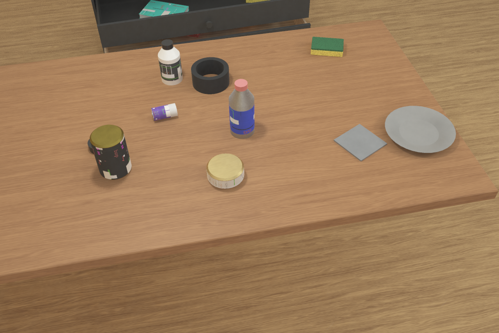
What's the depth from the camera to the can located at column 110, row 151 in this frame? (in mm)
1175
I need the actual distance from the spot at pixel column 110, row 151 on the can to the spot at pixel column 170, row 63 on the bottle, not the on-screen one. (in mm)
359
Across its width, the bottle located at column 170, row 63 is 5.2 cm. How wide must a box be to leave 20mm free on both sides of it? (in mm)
92
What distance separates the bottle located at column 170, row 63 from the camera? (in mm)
1316
